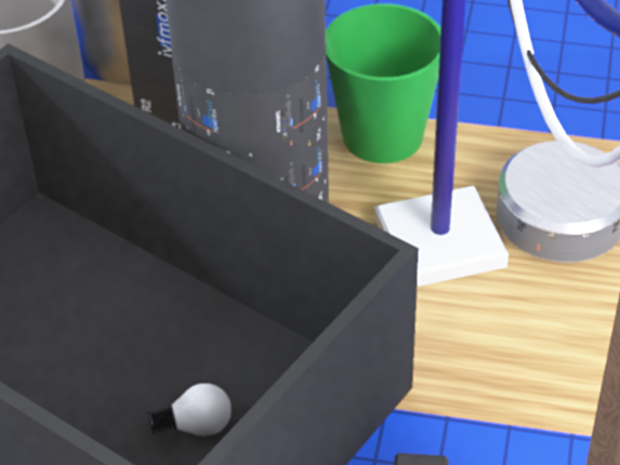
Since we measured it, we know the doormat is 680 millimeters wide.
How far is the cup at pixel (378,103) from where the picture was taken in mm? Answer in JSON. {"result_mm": 945}
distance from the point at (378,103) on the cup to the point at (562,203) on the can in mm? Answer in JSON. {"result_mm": 135}
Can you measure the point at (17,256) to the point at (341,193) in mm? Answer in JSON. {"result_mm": 214}
